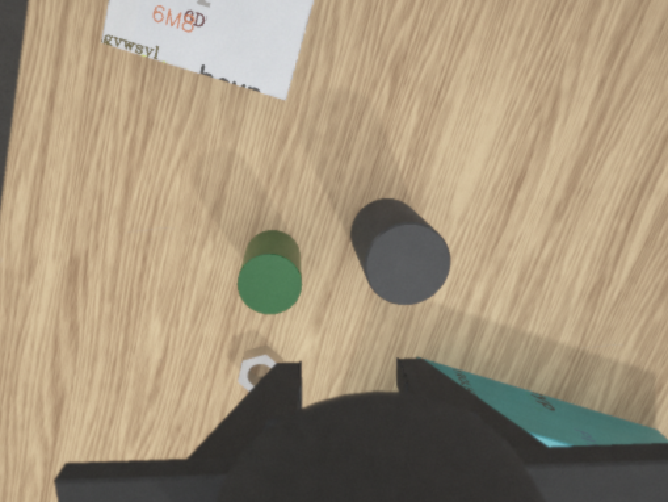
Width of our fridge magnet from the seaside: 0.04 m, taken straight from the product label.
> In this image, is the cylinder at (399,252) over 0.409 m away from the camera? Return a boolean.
false
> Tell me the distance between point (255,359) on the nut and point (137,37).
roughly 0.191 m
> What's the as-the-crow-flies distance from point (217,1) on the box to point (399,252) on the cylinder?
roughly 0.14 m
